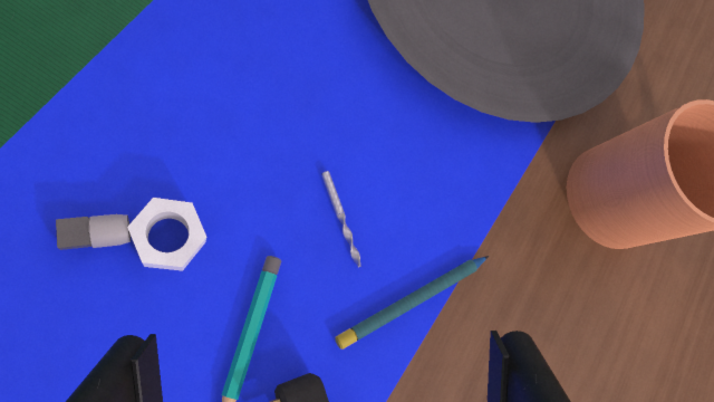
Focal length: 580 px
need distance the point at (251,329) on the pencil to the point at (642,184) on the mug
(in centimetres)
26.3 cm

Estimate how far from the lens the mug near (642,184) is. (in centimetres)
37.4 cm

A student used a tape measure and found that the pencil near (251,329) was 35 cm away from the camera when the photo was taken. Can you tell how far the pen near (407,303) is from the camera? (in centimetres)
38.1 cm

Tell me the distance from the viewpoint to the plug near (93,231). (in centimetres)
33 cm

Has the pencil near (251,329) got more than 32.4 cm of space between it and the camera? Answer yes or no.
yes

